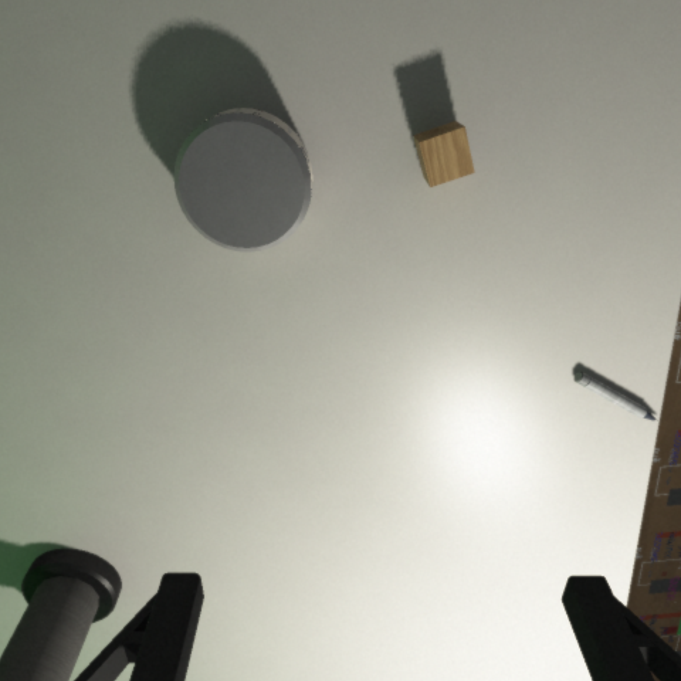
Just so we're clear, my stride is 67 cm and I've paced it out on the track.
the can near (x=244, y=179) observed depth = 34.5 cm
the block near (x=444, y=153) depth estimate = 34.7 cm
